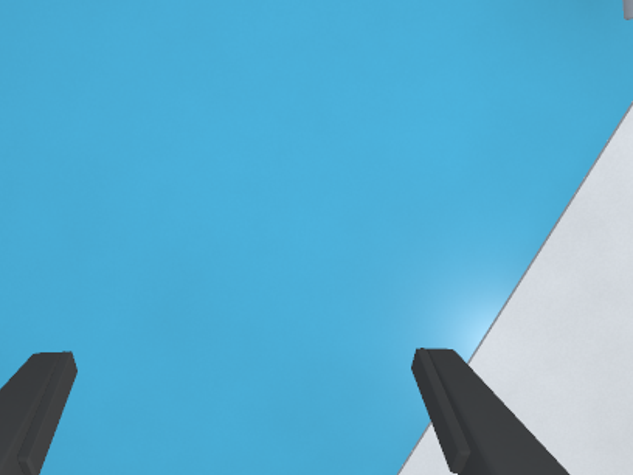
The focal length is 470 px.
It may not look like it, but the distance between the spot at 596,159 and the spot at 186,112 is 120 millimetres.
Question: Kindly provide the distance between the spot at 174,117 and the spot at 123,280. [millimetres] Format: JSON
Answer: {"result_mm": 50}

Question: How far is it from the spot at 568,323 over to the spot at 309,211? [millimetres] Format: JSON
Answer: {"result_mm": 87}

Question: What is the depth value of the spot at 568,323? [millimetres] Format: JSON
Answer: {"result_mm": 156}

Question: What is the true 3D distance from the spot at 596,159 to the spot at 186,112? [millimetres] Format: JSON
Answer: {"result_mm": 120}

